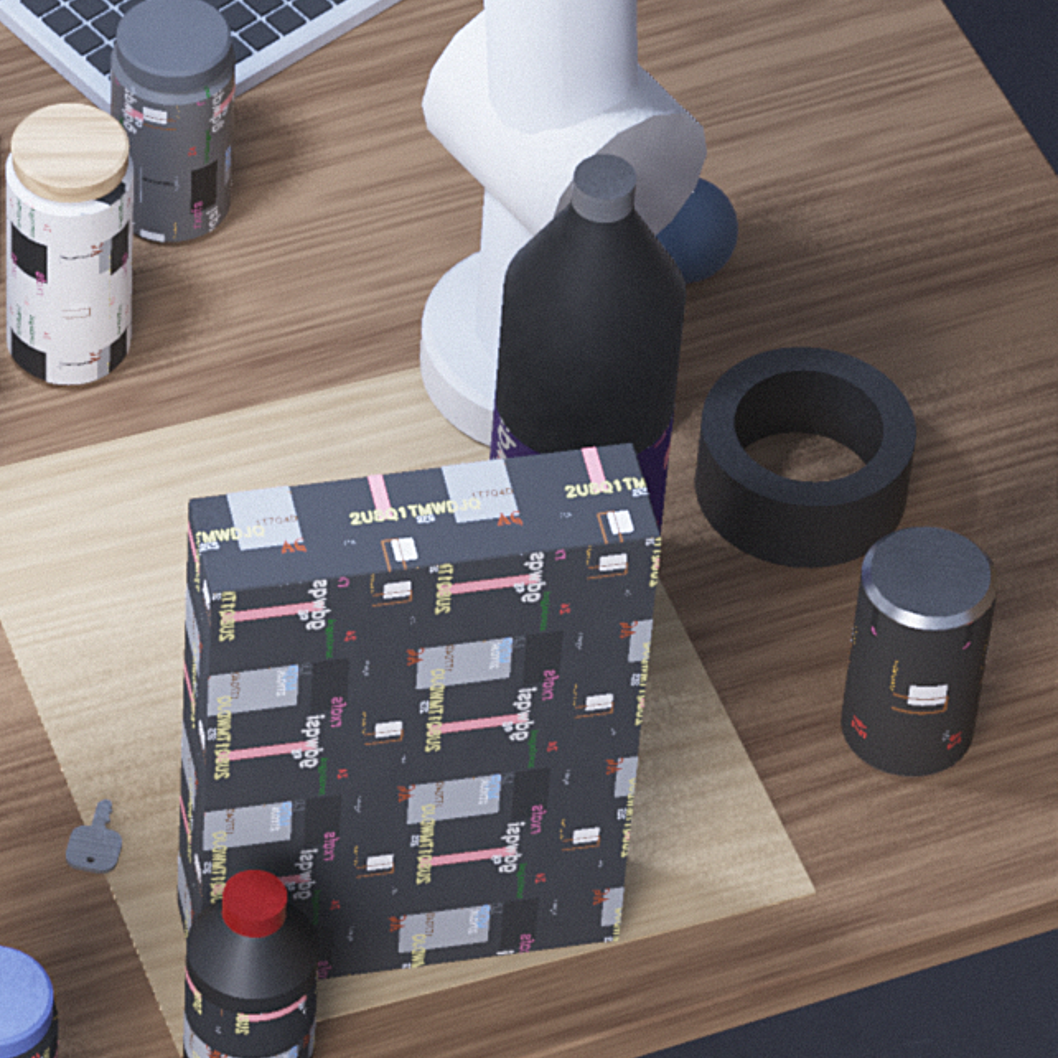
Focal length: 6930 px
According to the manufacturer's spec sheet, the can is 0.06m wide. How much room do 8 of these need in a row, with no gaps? That would be 0.48m.
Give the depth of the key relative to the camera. That's 3.18m.
